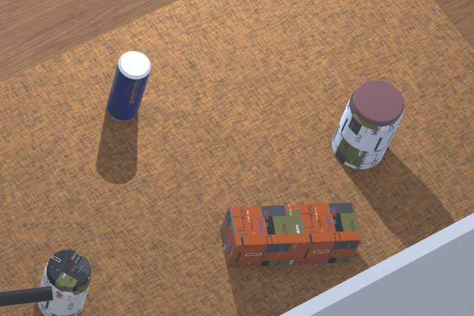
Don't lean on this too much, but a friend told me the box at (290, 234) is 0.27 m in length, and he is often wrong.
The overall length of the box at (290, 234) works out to 0.21 m.
